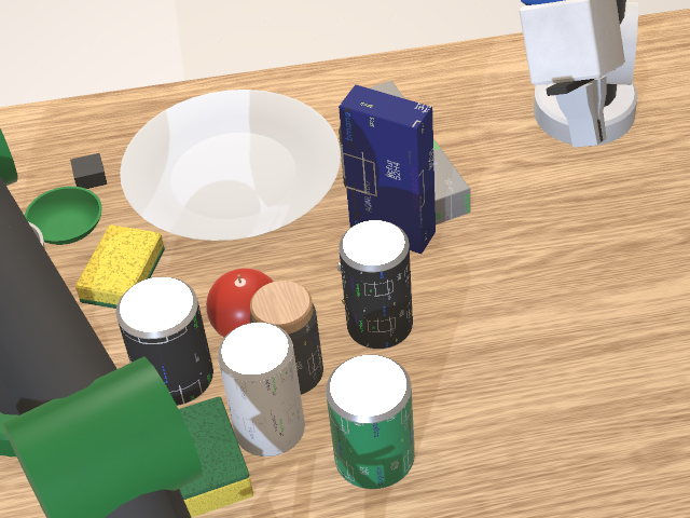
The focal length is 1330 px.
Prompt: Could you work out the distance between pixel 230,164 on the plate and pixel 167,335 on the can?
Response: Around 34.6 cm, point to point.

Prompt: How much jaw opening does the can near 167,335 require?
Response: I'd put it at 7 cm.

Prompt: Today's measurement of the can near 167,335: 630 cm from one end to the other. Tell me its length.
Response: It looks closer to 12.5 cm, so I'd double-check that 630 cm.

